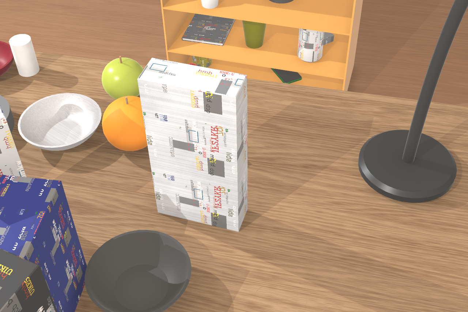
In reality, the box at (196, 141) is 104 mm wide.
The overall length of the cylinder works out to 61 mm.
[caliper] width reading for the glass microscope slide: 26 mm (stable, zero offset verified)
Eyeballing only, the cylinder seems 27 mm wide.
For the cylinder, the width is 29 mm.
